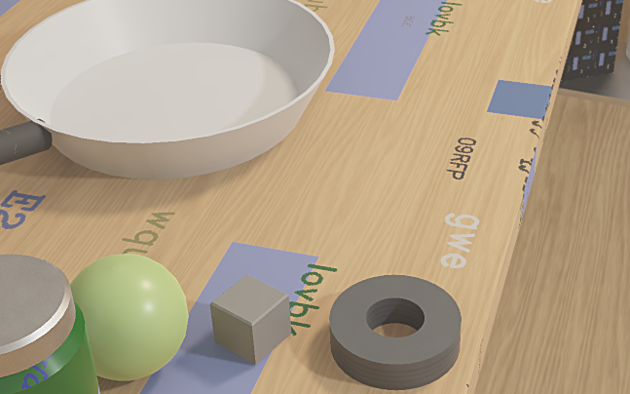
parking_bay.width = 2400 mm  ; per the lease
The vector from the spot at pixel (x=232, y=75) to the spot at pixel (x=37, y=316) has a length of 453 mm.
